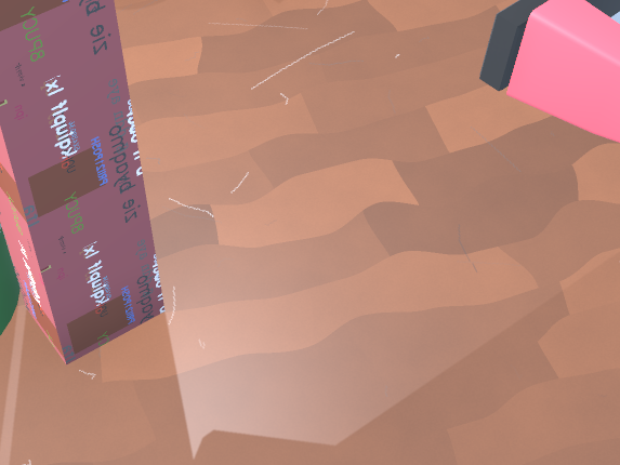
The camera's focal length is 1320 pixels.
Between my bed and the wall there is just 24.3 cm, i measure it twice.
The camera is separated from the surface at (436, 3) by 64.8 cm.
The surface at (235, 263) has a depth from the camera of 54.6 cm.
